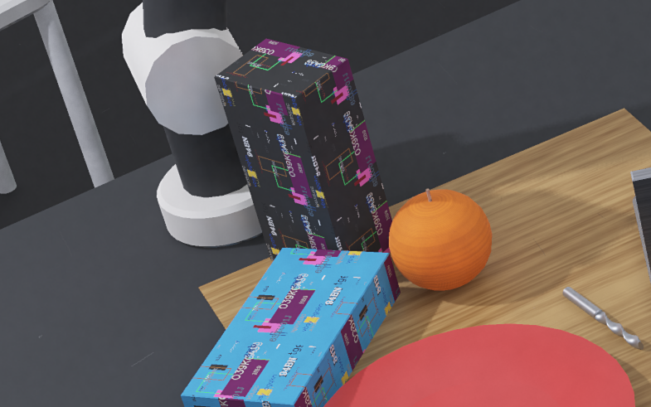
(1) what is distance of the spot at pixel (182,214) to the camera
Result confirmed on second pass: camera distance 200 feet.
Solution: I think there's been a mix-up: it looks like 6.1 feet, not 200 feet.
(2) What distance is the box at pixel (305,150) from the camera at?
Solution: about 5.6 feet
